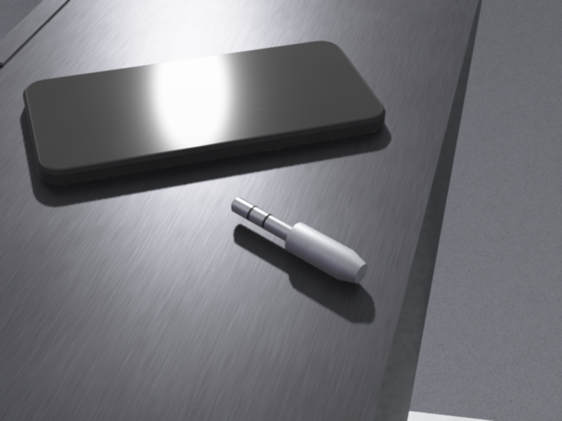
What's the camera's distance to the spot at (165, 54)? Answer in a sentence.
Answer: The spot at (165, 54) sits about 455 mm away.
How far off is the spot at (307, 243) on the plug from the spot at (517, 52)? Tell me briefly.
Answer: Approximately 3065 mm.
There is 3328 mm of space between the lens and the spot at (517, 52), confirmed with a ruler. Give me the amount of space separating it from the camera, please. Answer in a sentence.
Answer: It's 3328 mm.
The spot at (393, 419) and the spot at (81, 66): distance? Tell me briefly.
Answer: Straight line: 246 mm.
